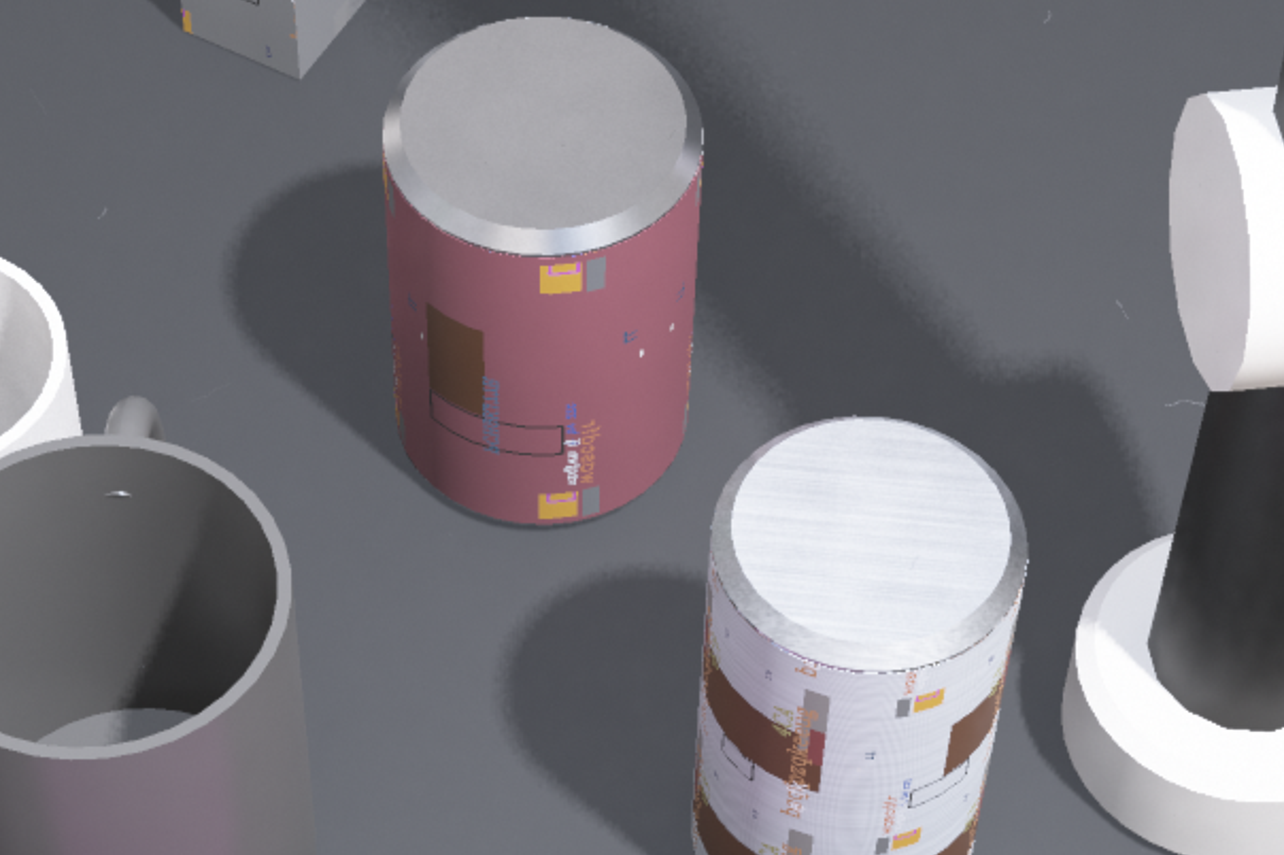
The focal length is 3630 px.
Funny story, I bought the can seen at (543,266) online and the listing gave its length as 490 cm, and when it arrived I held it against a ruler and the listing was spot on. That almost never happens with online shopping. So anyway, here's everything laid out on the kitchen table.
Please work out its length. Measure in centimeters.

I think there's been a mix-up: it looks like 12.5 cm, not 490 cm.

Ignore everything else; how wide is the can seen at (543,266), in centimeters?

7.1 cm

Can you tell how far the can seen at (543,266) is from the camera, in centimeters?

82 cm

